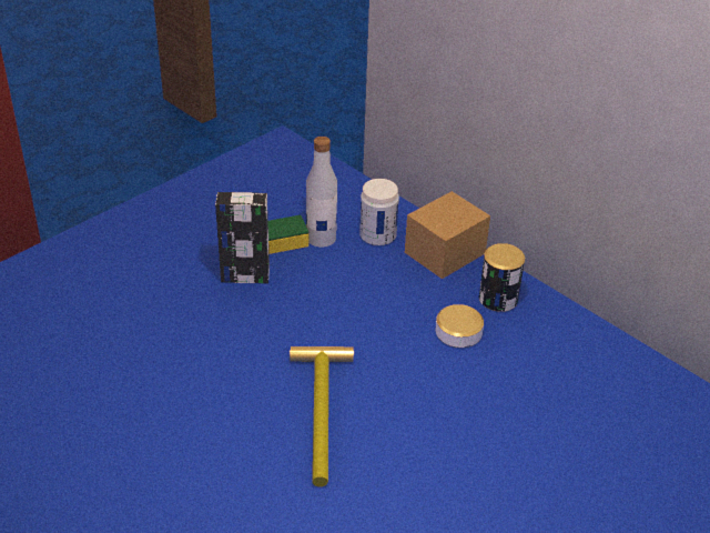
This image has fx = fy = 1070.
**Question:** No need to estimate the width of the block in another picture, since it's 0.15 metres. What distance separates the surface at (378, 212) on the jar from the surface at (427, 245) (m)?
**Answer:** about 0.12 metres

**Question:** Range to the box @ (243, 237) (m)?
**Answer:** about 1.97 metres

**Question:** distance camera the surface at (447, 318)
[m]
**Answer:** about 1.93 metres

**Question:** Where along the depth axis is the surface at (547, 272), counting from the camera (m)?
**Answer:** about 2.46 metres

